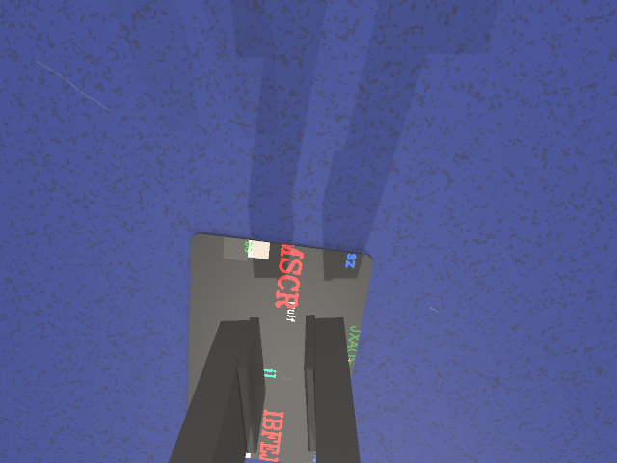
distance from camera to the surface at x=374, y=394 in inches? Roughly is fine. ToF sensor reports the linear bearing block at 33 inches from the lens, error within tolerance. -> 6 inches
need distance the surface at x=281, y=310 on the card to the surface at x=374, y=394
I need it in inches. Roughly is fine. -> 2 inches
